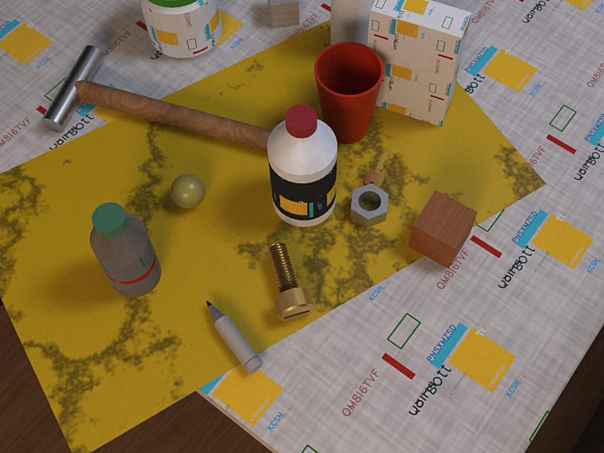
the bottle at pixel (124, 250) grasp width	0.05m.
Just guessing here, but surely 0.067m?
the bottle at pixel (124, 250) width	0.05m.
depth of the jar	0.91m.
